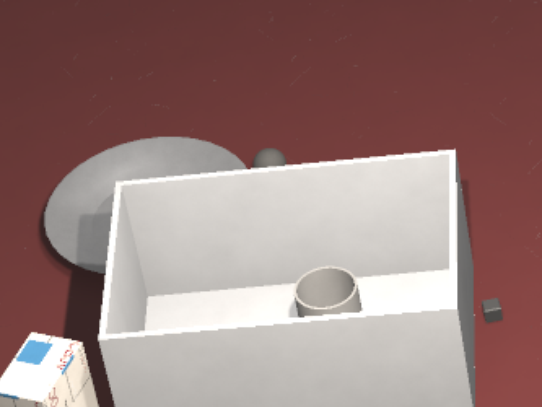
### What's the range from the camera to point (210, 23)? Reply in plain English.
4.2 m or so.

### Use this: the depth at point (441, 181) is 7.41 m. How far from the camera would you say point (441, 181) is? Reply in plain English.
That's 7.41 m.

